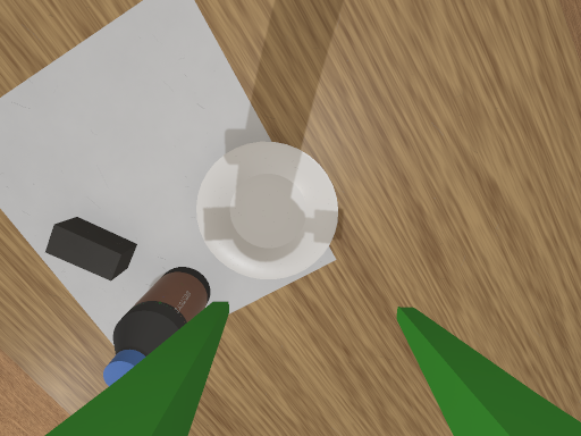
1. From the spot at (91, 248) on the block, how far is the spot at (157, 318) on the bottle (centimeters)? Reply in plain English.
approx 12.3 cm
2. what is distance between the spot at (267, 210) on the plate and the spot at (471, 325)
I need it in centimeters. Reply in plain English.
Straight line: 30.6 cm.
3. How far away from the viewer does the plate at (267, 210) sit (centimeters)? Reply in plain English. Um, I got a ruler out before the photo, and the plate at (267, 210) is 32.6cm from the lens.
No need to estimate: it's 32.6 cm.
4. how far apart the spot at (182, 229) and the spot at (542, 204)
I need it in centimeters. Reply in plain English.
Straight line: 42.4 cm.
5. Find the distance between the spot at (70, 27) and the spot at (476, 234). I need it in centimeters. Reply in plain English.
Straight line: 49.2 cm.
